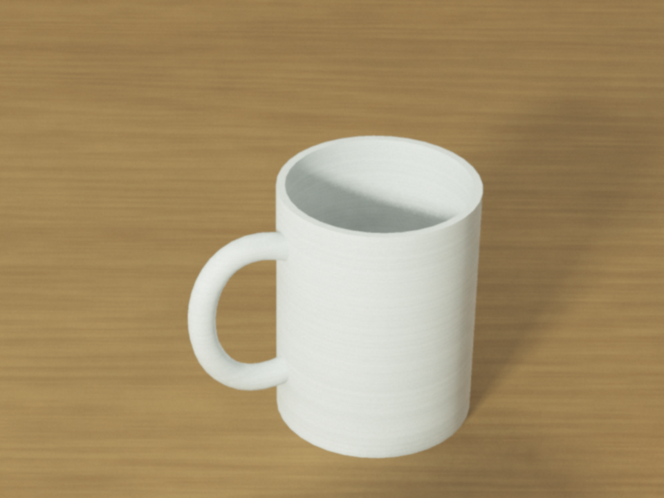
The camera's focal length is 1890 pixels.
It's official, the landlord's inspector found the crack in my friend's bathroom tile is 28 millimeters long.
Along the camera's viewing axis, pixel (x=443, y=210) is 727 millimeters out.
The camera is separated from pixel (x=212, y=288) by 682 millimeters.
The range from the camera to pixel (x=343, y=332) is 685 millimeters.
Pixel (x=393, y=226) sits 742 millimeters from the camera.
